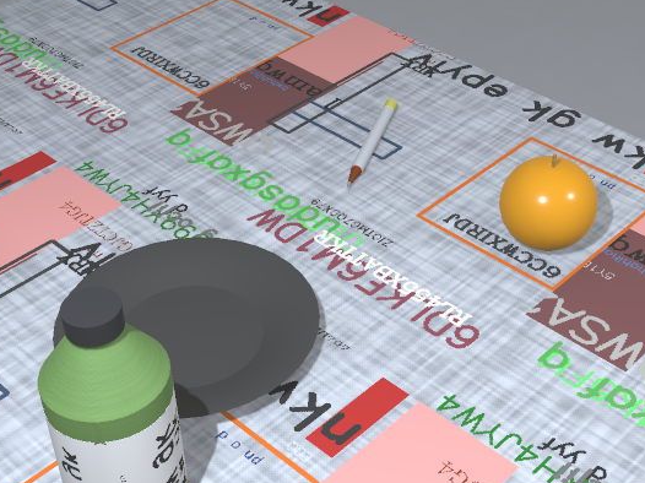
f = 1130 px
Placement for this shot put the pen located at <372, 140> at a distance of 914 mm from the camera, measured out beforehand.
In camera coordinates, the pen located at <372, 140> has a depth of 914 mm.
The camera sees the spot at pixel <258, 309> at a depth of 766 mm.
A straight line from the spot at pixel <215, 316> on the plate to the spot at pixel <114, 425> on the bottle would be 210 mm long.
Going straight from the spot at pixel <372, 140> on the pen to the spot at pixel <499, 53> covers 1953 mm.
